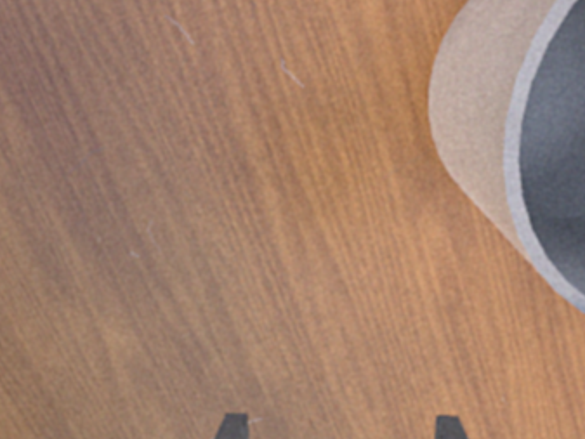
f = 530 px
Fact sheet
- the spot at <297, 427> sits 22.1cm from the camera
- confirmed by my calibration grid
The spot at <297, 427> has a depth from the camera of 22.1cm.
